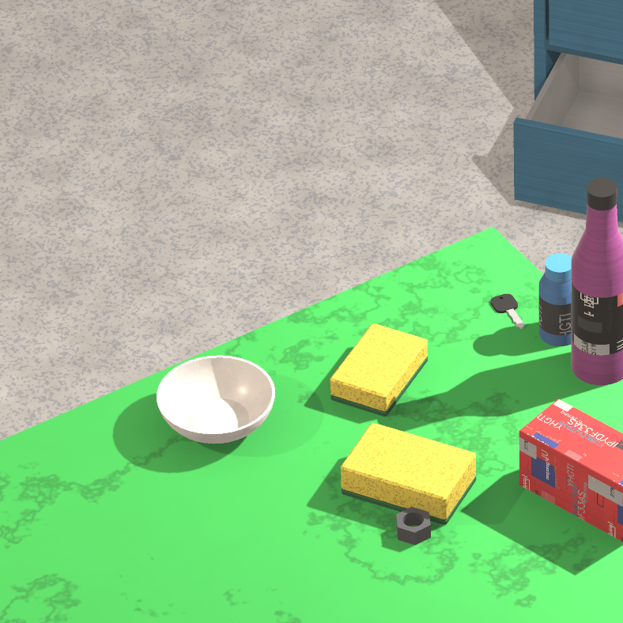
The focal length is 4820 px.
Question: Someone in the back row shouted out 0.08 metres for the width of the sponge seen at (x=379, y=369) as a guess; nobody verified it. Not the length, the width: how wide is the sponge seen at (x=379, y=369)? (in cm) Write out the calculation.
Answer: Distance from the camera ≈ 482.4 cm
Edges: (352, 349), (405, 389)
Apparent size = √((405 − 352)² + (389 − 349)²) = 66 px
True size = distance from the camera × apparent size / focal length = 482.4 × 66 / 4820 = 6.6 cm
